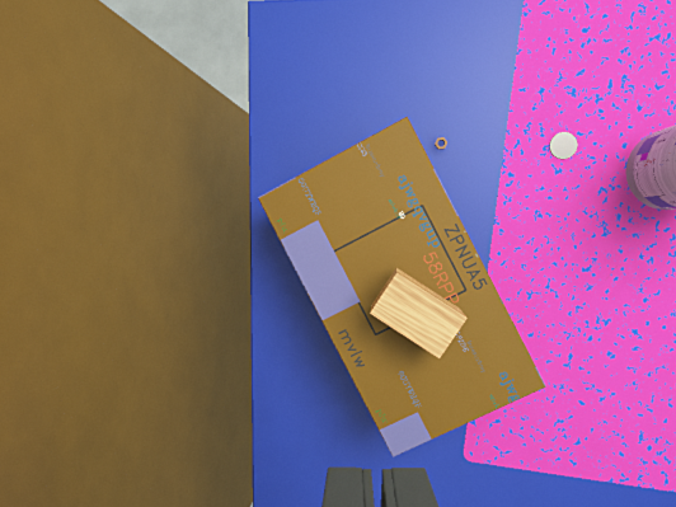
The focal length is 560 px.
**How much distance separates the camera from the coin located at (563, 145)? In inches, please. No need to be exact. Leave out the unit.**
19

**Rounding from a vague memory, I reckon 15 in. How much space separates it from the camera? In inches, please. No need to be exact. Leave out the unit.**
19

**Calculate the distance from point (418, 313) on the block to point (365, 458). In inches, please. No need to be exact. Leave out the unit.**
8

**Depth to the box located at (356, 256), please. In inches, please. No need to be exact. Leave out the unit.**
16

